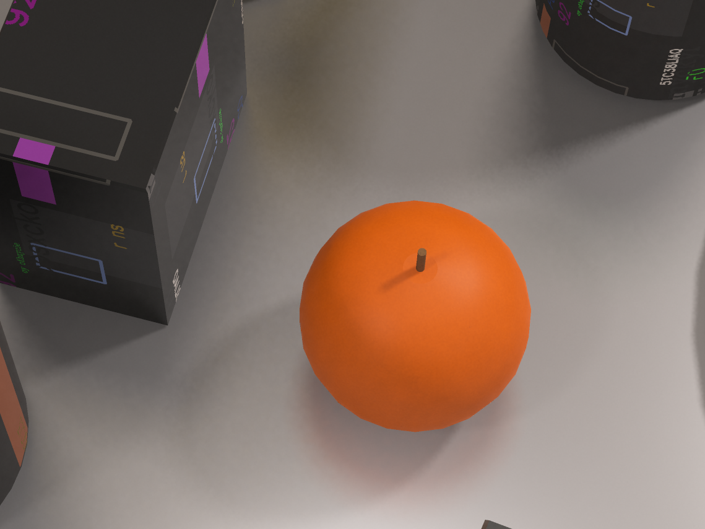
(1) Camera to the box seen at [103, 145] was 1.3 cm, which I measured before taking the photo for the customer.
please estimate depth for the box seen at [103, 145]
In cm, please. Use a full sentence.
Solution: I think there's been a mix-up: it looks like 54.7 cm, not 1.3 cm.
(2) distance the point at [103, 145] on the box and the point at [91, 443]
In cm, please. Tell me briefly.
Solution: Looks like 10.4 cm.
